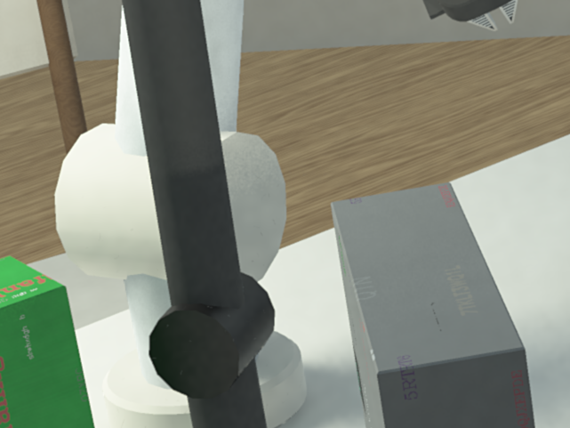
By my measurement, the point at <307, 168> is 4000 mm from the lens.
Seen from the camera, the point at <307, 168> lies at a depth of 4000 mm.
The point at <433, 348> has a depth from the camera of 767 mm.
